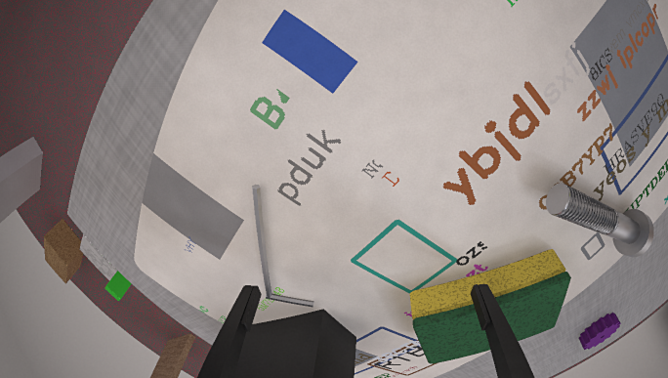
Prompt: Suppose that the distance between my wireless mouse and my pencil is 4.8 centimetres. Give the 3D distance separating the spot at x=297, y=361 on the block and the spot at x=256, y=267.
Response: approx 6.4 centimetres

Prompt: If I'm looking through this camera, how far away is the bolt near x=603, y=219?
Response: The bolt near x=603, y=219 sits about 9.1 centimetres away.

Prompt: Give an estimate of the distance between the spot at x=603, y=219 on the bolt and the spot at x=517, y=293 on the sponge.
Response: It's about 6.1 centimetres.

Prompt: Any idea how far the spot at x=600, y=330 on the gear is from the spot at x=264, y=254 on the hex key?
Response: Straight line: 33.8 centimetres.

